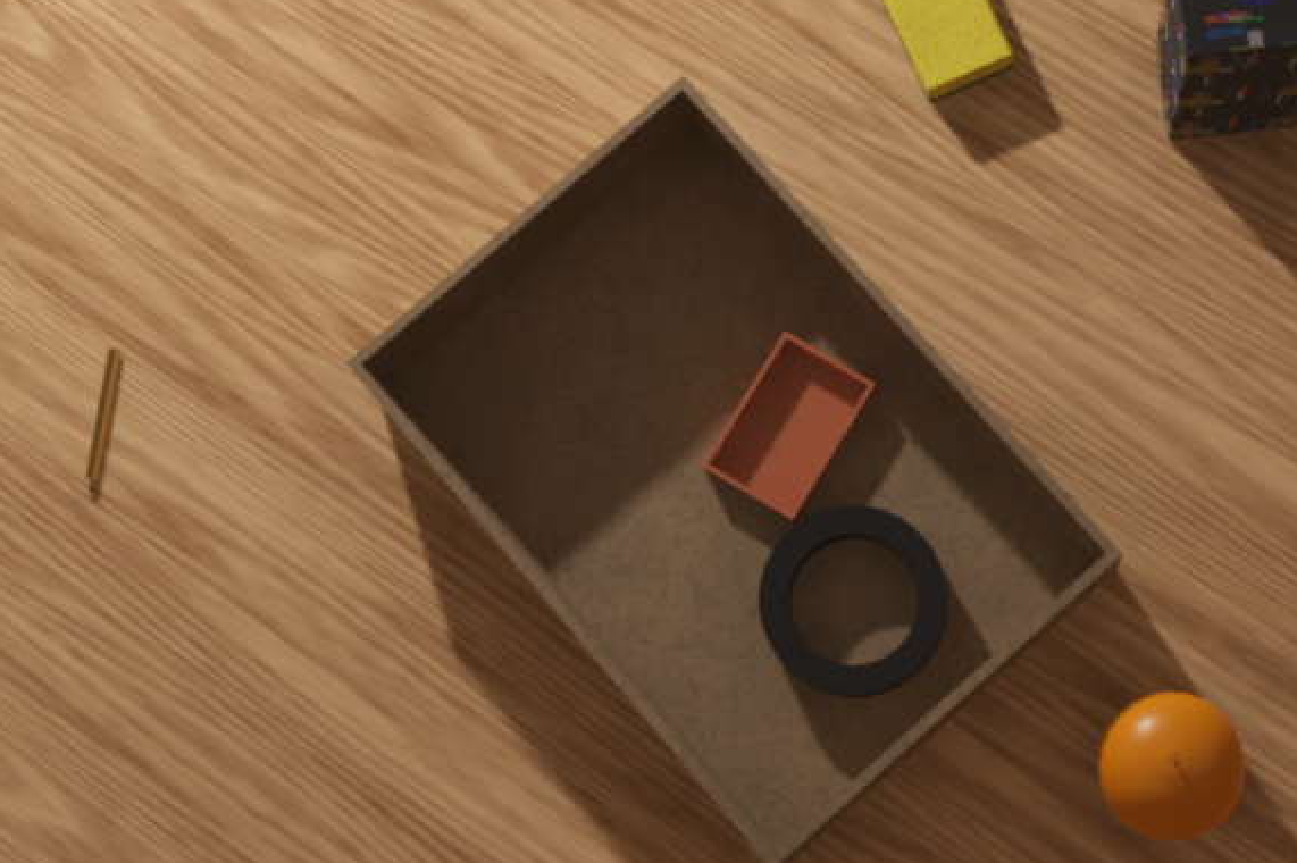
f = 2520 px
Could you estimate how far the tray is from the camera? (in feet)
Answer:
The camera depth at the tray is 4.9 feet.
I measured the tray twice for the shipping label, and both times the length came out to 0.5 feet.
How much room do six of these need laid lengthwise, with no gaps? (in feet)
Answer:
Going by the figure you gave, it's 3 feet.
